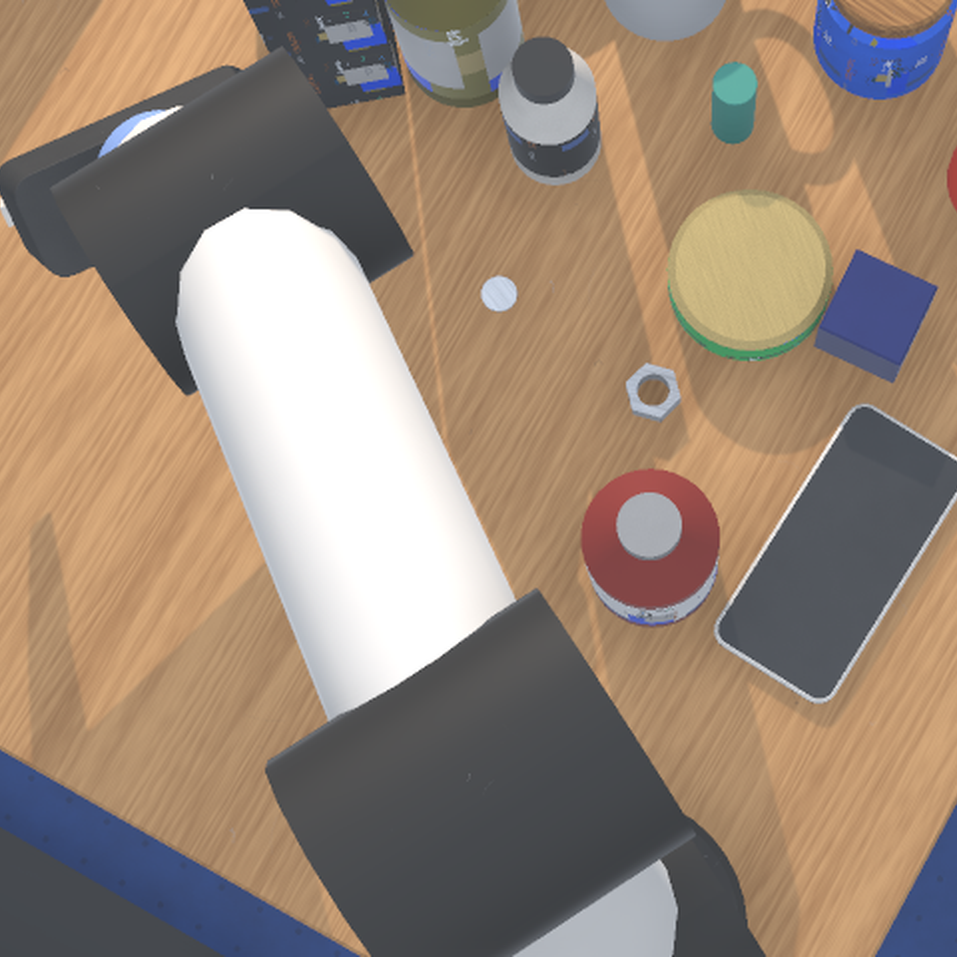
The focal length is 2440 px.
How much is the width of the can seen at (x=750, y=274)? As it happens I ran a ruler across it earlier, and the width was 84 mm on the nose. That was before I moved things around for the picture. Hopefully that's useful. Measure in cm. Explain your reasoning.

True span = 8.4 cm (your figure)
There's nothing to calculate: the width is 8.4 cm.
